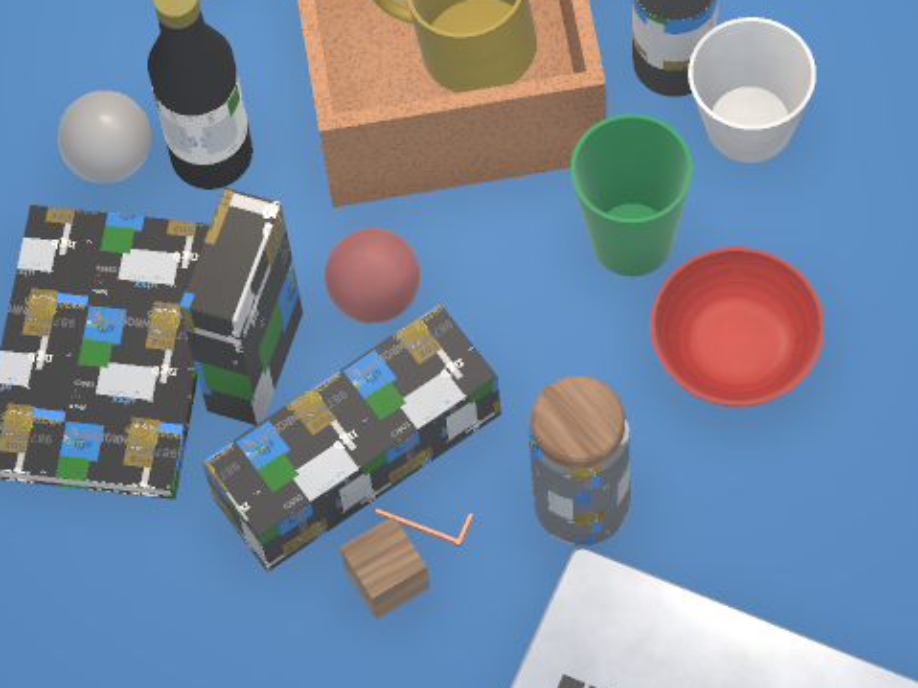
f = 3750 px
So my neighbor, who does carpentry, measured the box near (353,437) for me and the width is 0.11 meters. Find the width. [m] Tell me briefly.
In reality, the box near (353,437) is 0.11 meters wide.
